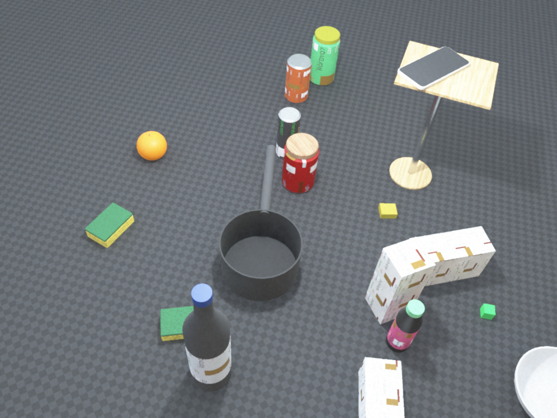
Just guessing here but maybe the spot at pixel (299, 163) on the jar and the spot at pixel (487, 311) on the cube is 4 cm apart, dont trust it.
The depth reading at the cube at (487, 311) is 108 cm.
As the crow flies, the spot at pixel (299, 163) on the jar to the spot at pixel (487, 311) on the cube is 50 cm.
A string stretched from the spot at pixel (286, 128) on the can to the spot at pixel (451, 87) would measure 39 cm.
